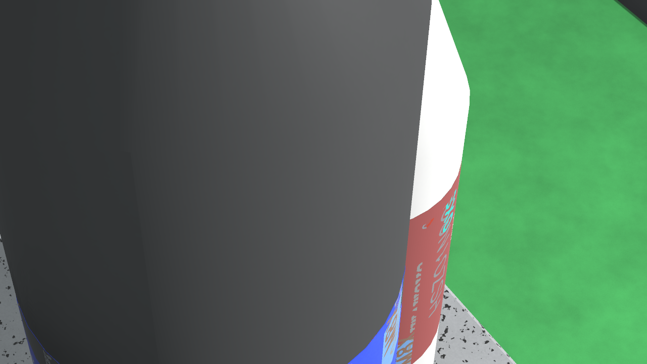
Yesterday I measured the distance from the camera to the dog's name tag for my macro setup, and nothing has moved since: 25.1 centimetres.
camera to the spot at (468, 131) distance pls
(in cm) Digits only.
164.3
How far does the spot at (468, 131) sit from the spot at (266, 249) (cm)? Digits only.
142
